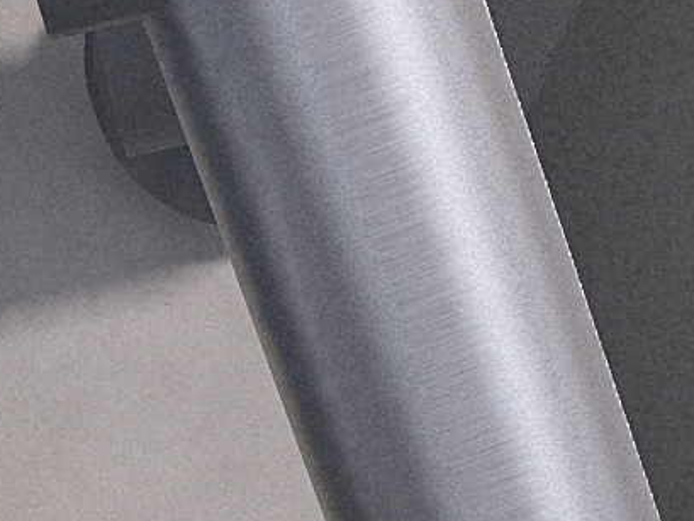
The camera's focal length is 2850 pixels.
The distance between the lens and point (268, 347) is 0.66 m.
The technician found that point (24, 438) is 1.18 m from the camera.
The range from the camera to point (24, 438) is 1.18 m.
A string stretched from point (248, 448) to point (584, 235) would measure 0.7 m.
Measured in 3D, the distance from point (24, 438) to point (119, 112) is 0.18 m.
